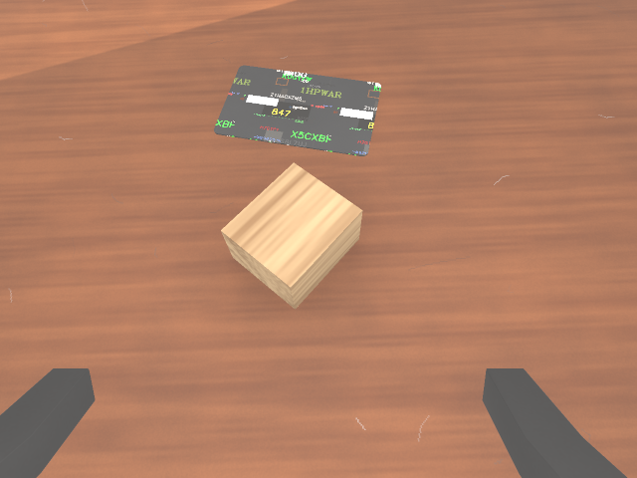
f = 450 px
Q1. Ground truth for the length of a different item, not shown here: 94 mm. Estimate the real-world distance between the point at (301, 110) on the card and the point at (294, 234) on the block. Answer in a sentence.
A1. The direct distance between the point at (301, 110) on the card and the point at (294, 234) on the block works out to 97 mm.

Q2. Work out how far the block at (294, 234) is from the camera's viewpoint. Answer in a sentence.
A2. Measured from the camera, the block at (294, 234) is 186 mm away.

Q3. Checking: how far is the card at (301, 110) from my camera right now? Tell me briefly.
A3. The camera depth at the card at (301, 110) is 252 mm.

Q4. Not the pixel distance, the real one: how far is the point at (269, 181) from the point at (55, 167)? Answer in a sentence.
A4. In the real scene, the point at (269, 181) and the point at (55, 167) are separated by 115 mm, point to point.

